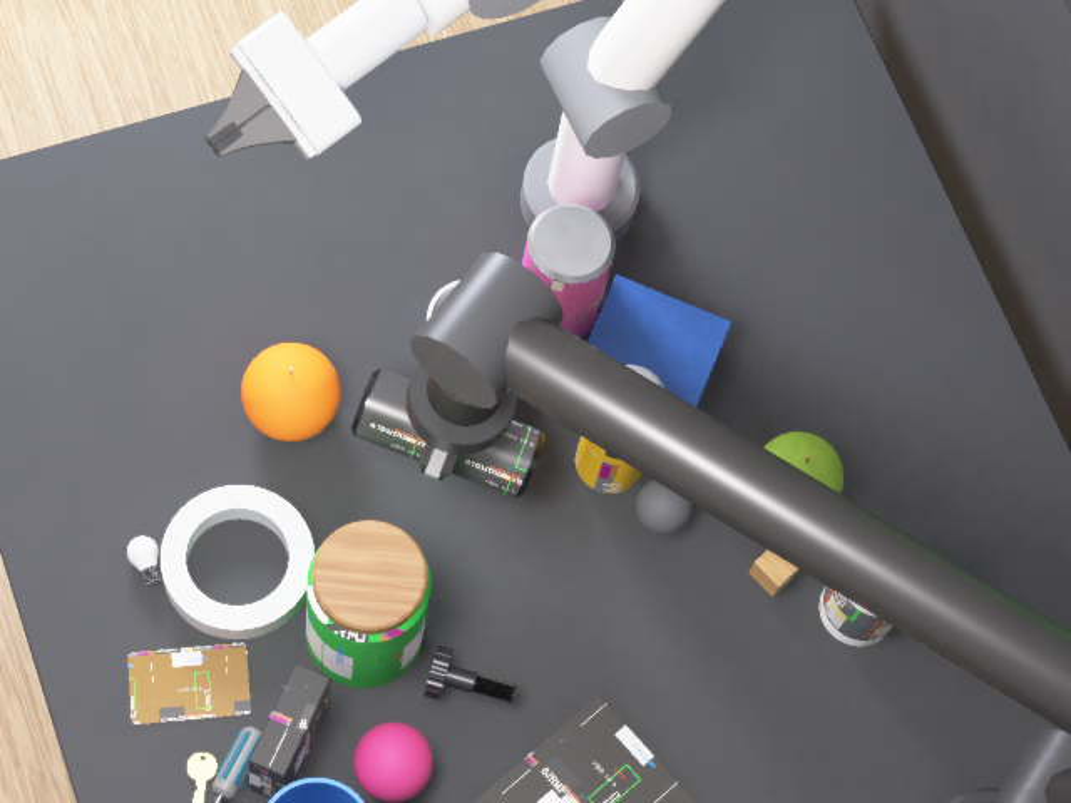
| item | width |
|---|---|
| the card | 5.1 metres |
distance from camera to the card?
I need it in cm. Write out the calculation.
5.1 metres can't be right, so I'll go by the picture.
True size ~ 5.2 cm
Endpoints: (185, 647), (191, 717)
Size in pixels = sqrt((191 - 185)**2 + (717 - 647)**2) = 70 px
Focal length ~ 2380 px
Distance = focal length * true size / size in pixels = 2380 * 5.2 / 70 = 176.8 cm
